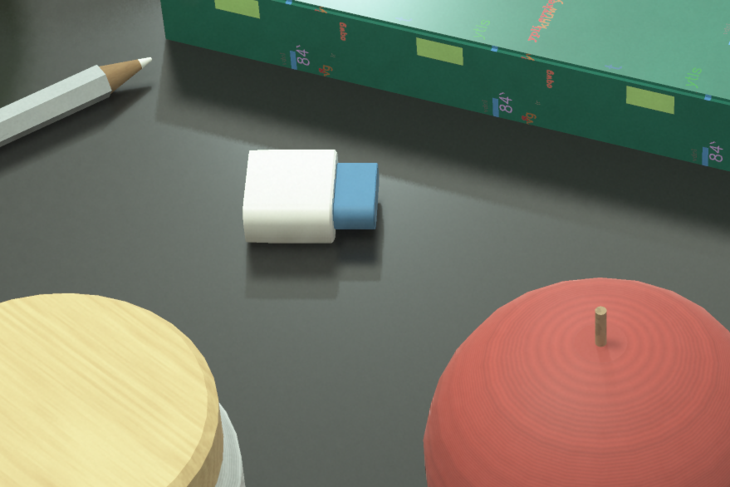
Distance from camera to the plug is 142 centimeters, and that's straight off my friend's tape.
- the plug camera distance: 142 centimeters
